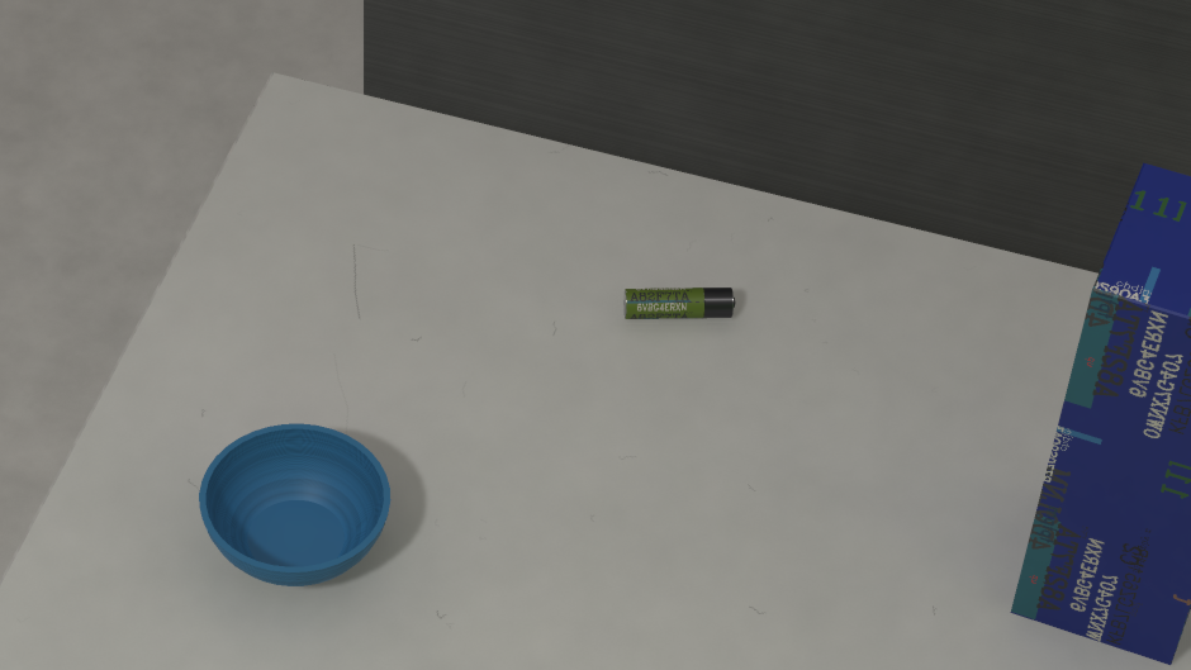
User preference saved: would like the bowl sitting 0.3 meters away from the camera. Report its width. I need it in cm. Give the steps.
Depth ≈ 142.7 cm
Edges: (199, 504), (389, 504)
Apparent span = 389 − 199 = 190 px
Focal length ≈ 3250 px
True span = depth × apparent span ÷ focal length = 142.7 × 190 ÷ 3250 = 8.3 cm
